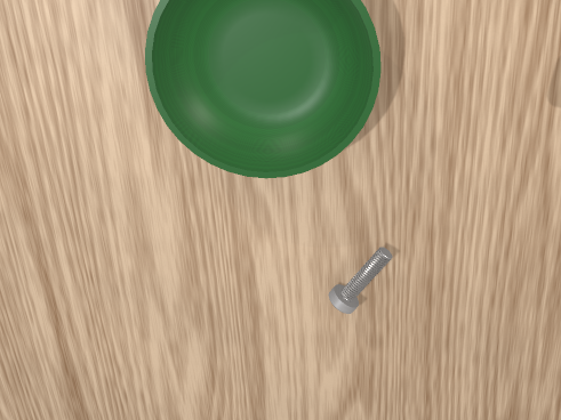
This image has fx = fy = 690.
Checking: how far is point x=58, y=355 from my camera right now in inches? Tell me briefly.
Along the camera's viewing axis, point x=58, y=355 is 15.7in out.

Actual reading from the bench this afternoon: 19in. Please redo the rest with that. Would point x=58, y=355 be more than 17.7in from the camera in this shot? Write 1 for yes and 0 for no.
1

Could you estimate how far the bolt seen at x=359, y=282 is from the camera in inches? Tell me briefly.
The distance between the lens and the bolt seen at x=359, y=282 is 16.1in.

